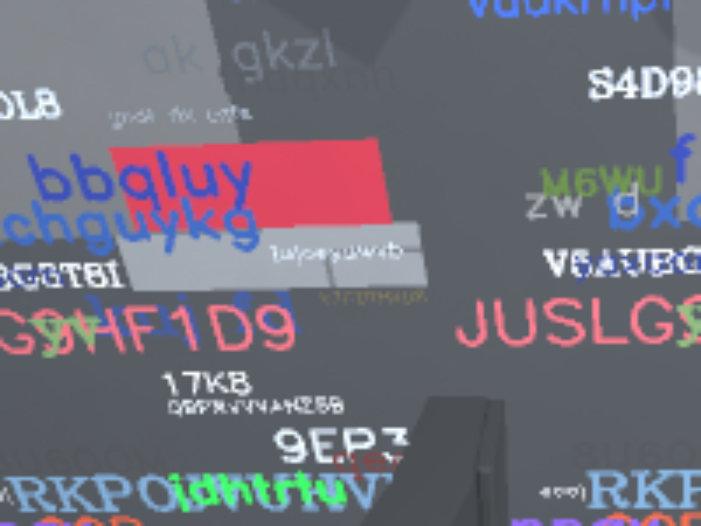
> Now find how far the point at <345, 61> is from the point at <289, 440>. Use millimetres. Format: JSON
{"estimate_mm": 210}
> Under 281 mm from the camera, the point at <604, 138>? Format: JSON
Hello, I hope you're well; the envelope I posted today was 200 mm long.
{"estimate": false}
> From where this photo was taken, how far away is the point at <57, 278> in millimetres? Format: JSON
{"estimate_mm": 537}
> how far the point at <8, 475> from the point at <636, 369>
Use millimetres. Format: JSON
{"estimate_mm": 343}
